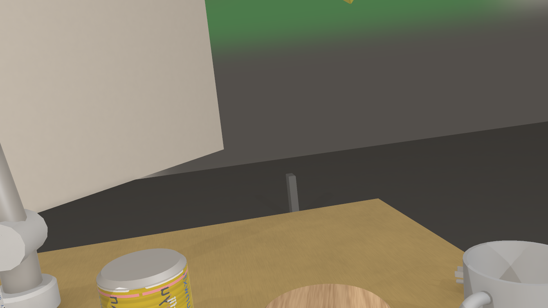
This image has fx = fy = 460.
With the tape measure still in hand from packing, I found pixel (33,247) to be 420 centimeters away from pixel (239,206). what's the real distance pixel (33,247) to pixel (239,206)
420 centimeters
